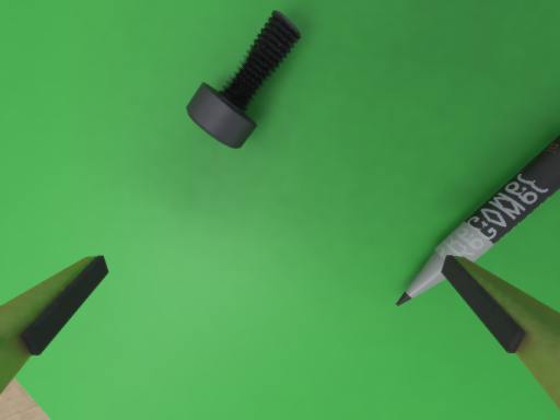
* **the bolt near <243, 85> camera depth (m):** 0.094
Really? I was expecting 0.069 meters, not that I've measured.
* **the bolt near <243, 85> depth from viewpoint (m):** 0.094
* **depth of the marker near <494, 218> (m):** 0.104
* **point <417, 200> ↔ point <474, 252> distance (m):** 0.027
